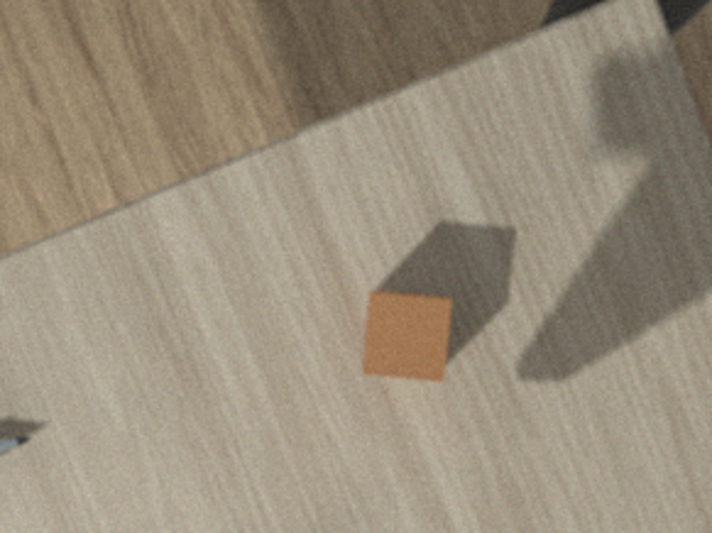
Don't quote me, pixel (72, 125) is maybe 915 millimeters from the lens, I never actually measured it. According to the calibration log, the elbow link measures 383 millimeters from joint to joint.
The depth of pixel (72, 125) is 1129 millimeters.
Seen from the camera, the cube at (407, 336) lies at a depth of 184 millimeters.
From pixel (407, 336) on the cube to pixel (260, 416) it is 59 millimeters.
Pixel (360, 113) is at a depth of 209 millimeters.
